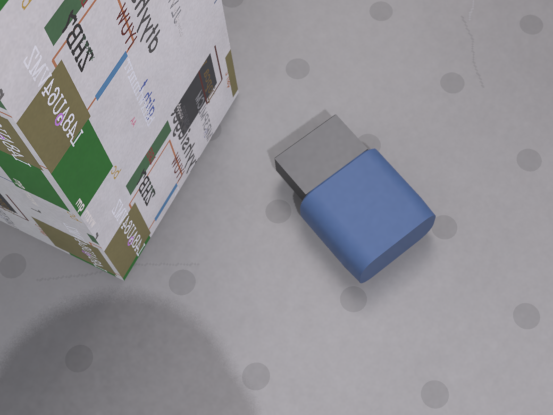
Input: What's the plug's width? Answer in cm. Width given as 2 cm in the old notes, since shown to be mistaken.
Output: Approximately 2.7 cm.
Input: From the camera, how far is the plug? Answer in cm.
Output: Approximately 23.2 cm.
